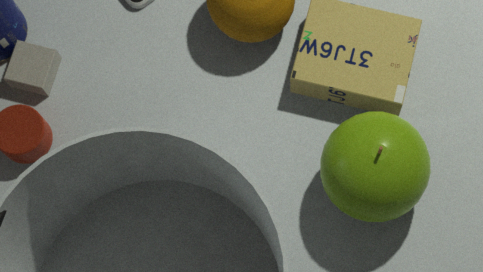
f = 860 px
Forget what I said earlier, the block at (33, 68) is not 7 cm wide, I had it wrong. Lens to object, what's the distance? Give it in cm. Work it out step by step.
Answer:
Real size ≈ 3.6 cm
Opposite edges: (10, 60), (55, 75)
Size in pixels = √((55 − 10)² + (75 − 60)²) = 47 px
Depth = focal length × real size ÷ size in pixels = 860 × 3.6 ÷ 47 = 65.9 cm
